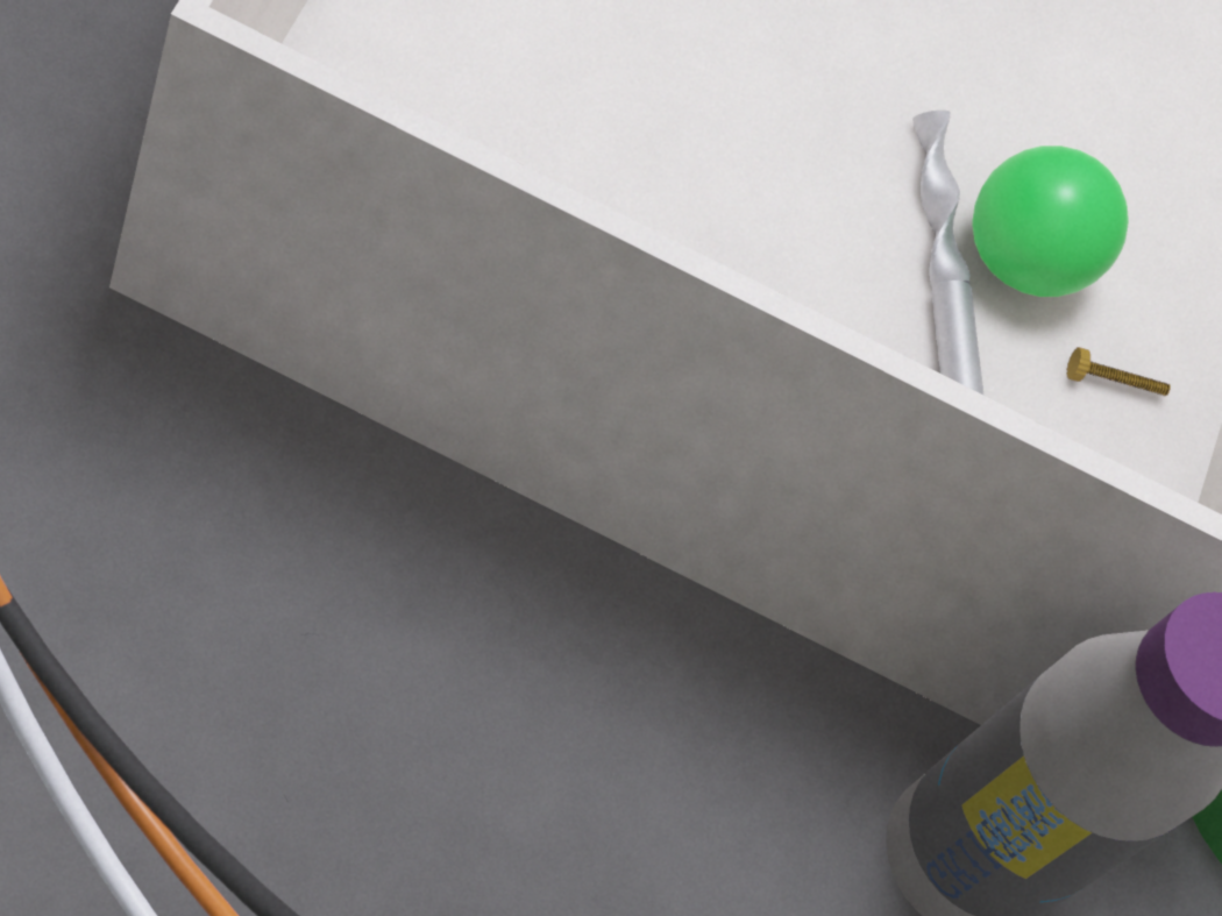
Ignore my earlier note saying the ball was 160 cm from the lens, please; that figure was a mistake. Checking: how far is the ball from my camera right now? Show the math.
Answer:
True size ~ 4.2 cm
Endpoints: (972, 221), (1128, 221)
Size in the image = 1128 - 972 = 156 px
Focal length ~ 2500 px
Distance = focal length * true size / size in the image = 2500 * 4.2 / 156 = 67.3 cm
